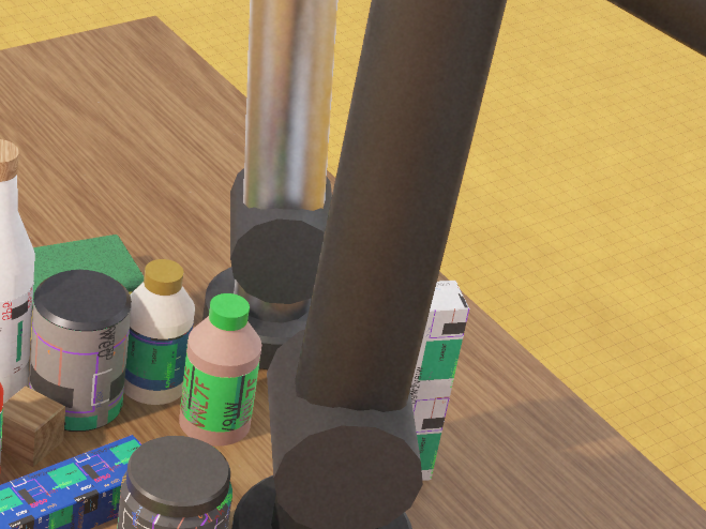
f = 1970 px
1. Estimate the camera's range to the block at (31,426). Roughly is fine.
148 cm
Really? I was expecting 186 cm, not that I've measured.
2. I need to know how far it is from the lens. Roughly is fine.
148 cm
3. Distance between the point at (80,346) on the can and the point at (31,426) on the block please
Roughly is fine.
7 cm
